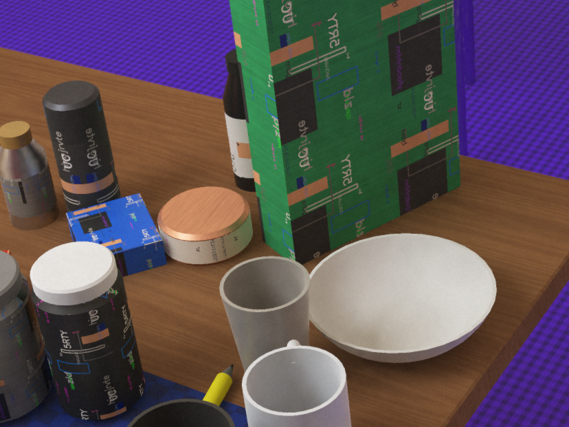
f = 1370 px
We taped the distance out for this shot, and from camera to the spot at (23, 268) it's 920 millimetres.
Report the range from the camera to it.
920 millimetres
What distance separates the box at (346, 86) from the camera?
845 millimetres
